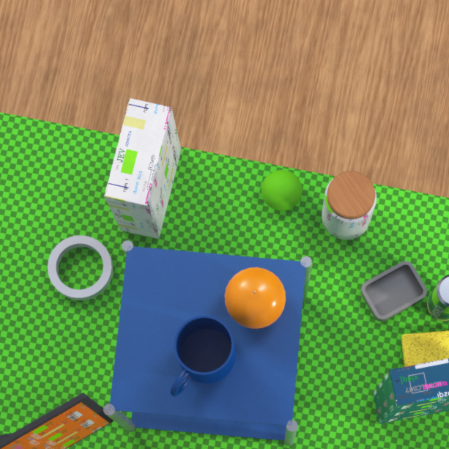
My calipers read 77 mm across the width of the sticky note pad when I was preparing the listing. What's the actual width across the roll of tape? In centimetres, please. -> Approx. 11 centimetres.
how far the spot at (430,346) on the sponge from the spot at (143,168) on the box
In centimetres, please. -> Approx. 54 centimetres.
